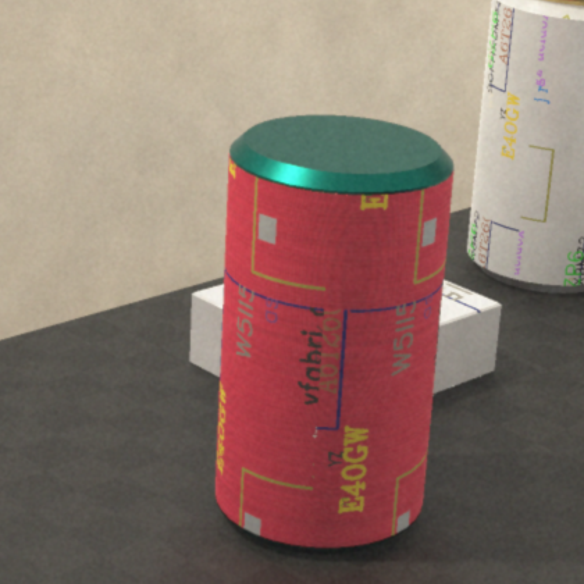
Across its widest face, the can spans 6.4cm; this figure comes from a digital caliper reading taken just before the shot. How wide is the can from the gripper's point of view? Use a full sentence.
Edge to edge, the can spans 6.4cm.

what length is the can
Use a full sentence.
The true length of the can, not its pixel size, is 13.3cm.

